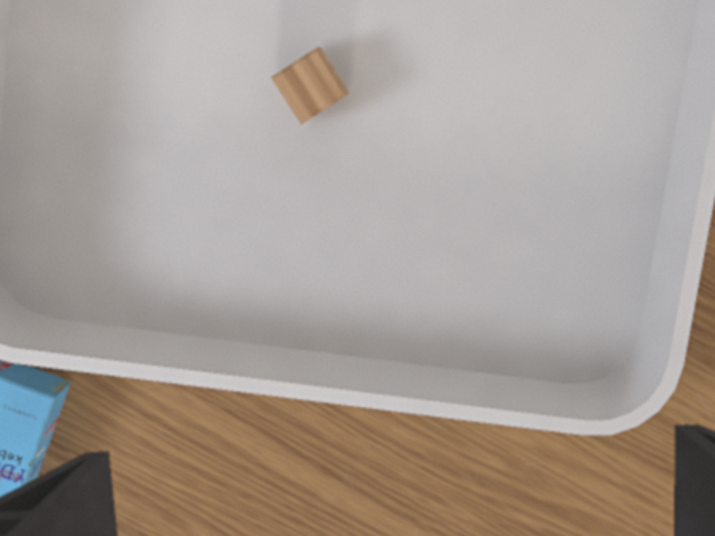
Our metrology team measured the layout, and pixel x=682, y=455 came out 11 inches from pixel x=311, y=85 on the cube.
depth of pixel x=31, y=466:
16 inches
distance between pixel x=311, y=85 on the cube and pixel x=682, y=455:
11 inches
